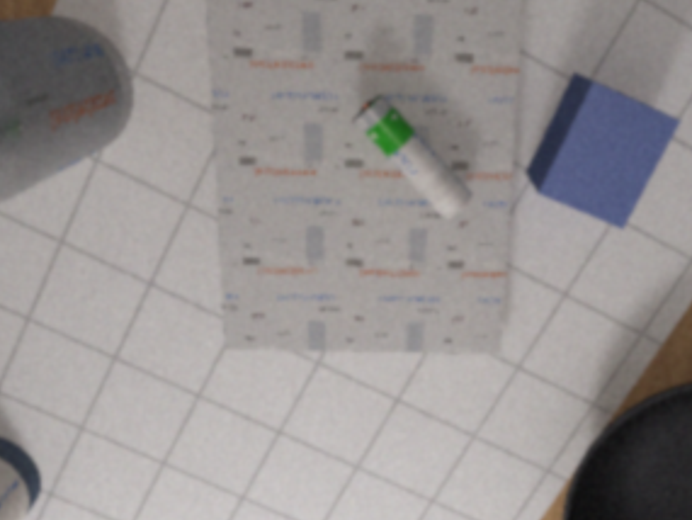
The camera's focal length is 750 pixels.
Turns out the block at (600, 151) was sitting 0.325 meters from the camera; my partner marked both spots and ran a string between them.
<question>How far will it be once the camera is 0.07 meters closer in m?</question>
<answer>0.255</answer>
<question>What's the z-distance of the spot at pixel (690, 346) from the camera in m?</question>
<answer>0.398</answer>
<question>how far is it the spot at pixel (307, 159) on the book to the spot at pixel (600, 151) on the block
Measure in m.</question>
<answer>0.139</answer>
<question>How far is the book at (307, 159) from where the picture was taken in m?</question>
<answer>0.366</answer>
